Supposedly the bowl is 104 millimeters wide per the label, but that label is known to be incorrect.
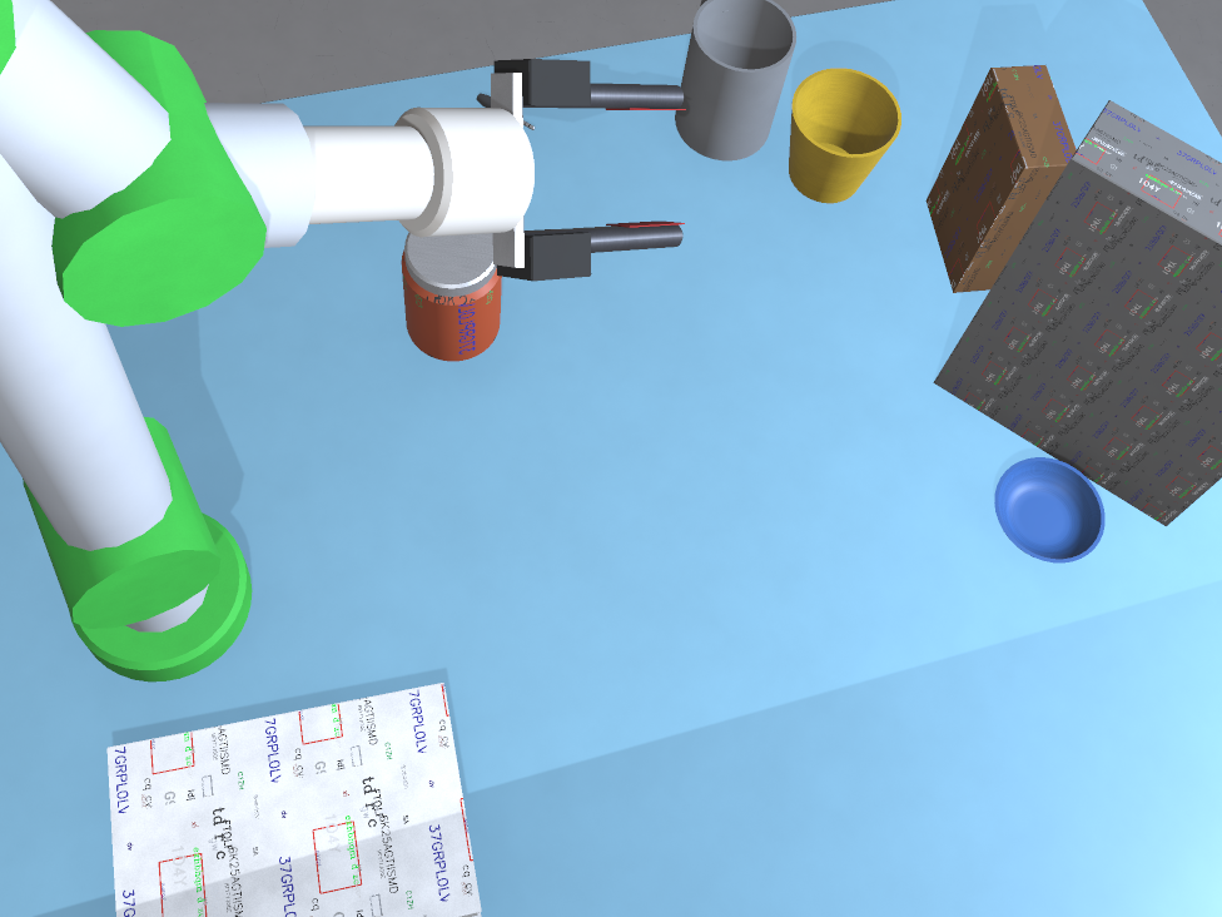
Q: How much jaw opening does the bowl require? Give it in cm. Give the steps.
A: Depth ≈ 106.4 cm
Endpoints: (1008, 469), (1091, 552)
Apparent size = √((1091 − 1008)² + (552 − 469)²) = 117 px
Focal length ≈ 1440 px
Actual size = depth × apparent size / focal length = 106.4 × 117 / 1440 = 8.6 cm
